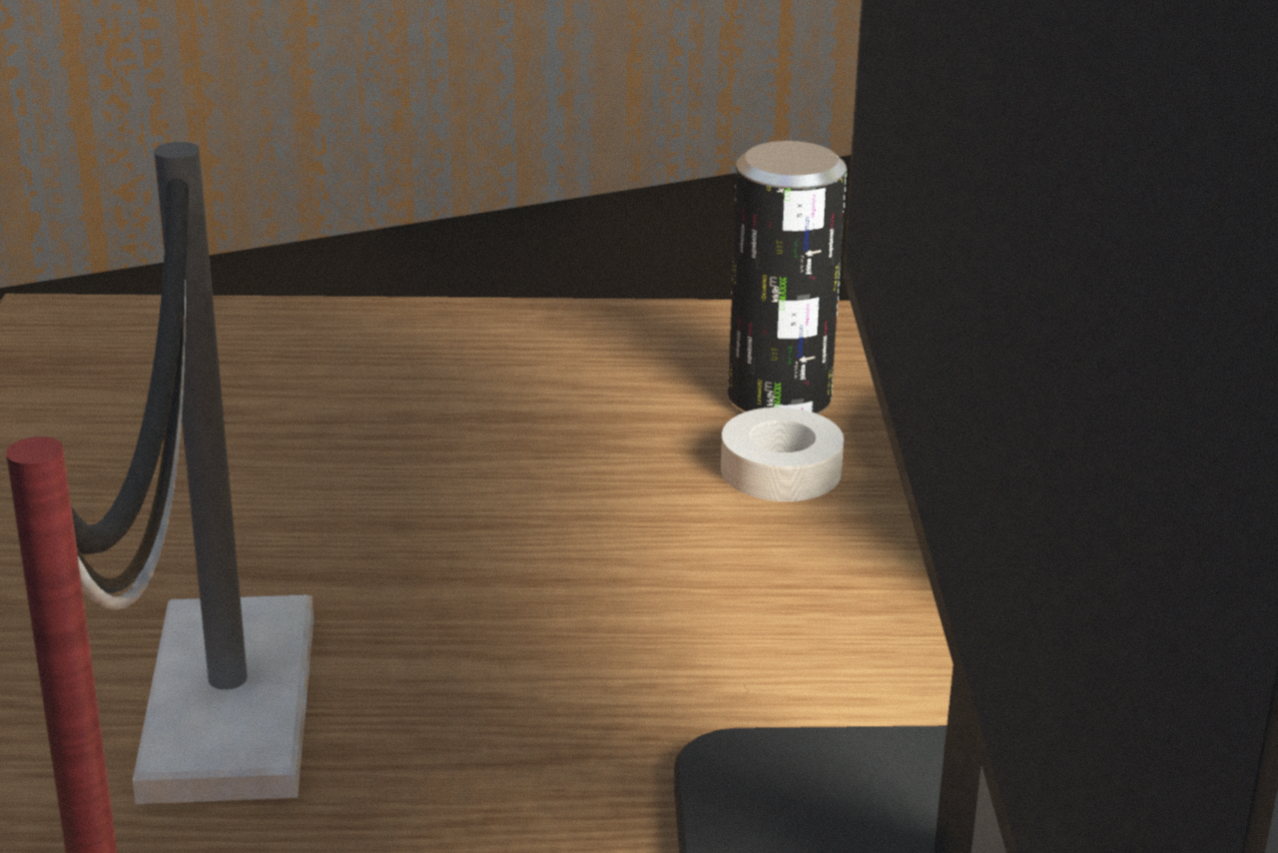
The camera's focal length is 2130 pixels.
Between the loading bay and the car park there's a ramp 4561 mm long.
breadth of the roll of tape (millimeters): 57
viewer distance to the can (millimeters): 1032
